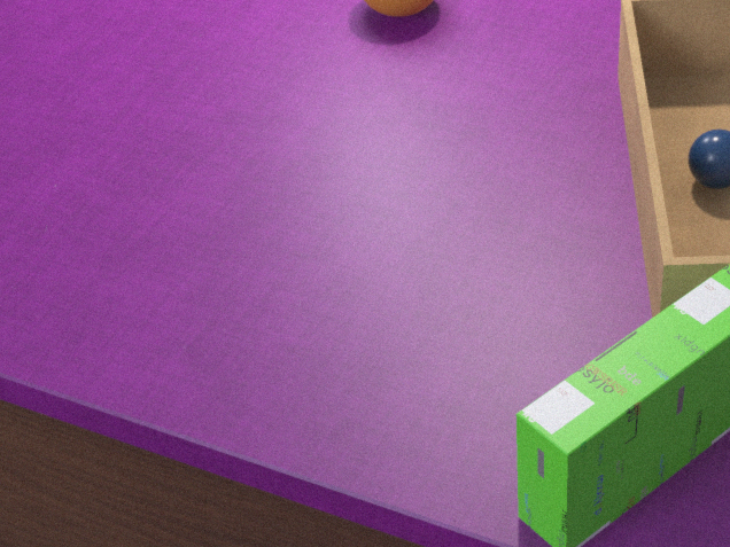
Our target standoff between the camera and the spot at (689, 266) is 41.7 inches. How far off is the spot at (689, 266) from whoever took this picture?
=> Approximately 34.4 inches.
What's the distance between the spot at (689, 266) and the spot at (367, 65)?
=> Approximately 15.8 inches.
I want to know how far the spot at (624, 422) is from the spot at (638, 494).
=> Approximately 3.1 inches.
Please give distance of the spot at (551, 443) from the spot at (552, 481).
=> Approximately 1.2 inches.
